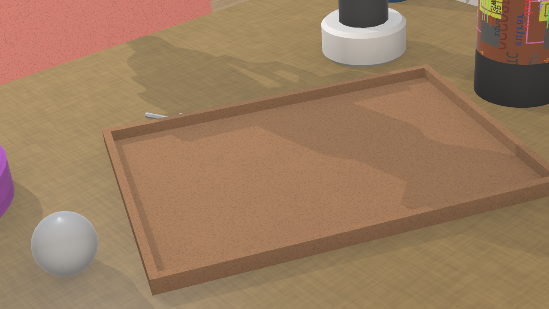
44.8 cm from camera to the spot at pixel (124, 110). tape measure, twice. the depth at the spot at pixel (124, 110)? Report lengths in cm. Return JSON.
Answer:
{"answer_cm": 44.8}
